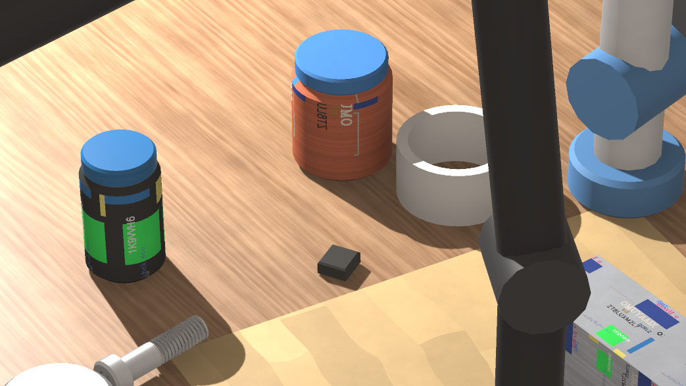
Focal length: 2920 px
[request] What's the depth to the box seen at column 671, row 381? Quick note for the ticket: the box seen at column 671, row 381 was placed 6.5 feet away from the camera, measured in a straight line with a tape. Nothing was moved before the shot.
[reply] 6.5 feet
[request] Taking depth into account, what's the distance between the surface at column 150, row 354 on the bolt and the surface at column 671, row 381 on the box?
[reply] ~1.2 feet
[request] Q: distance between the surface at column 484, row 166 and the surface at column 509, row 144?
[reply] ~1.4 feet
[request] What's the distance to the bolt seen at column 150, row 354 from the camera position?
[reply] ~6.8 feet
